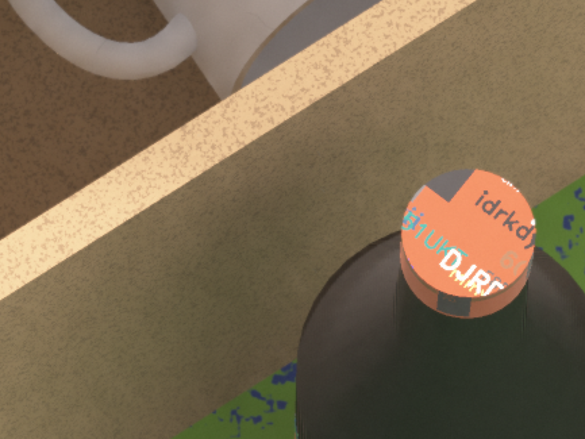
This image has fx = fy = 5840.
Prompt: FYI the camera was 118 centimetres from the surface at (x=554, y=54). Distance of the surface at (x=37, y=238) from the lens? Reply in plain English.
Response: The depth of the surface at (x=37, y=238) is 110 centimetres.

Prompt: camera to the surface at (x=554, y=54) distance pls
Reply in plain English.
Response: The distance from the camera to the surface at (x=554, y=54) is 118 centimetres.

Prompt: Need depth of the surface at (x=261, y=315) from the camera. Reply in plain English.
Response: Measured from the camera, the surface at (x=261, y=315) is 122 centimetres away.

